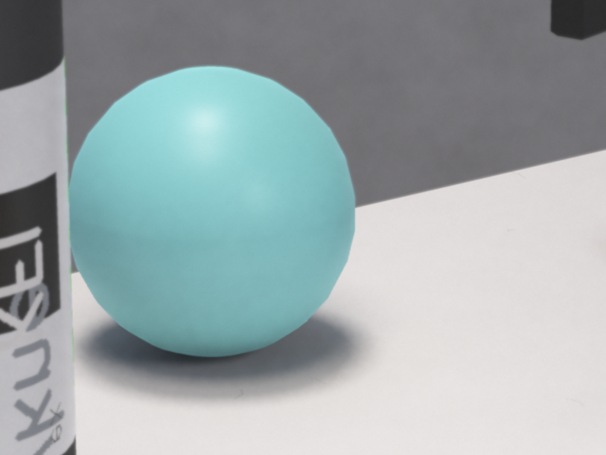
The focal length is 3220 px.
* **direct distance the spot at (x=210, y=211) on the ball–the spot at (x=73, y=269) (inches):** 101.1
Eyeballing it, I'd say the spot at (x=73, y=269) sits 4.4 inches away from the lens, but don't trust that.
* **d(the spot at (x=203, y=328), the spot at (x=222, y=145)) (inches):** 1.7
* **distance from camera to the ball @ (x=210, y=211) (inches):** 29.3
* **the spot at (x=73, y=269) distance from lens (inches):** 130
